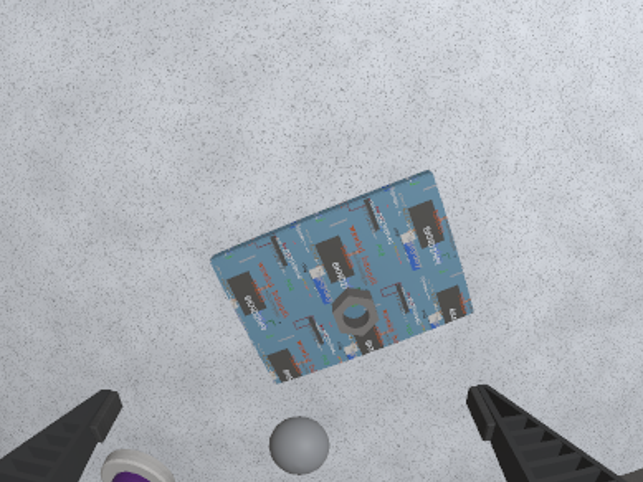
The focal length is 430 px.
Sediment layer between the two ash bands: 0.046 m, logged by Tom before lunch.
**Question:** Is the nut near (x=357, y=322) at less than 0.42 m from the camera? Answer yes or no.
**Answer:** Yes.

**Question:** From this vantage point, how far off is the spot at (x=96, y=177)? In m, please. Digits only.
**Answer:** 0.318

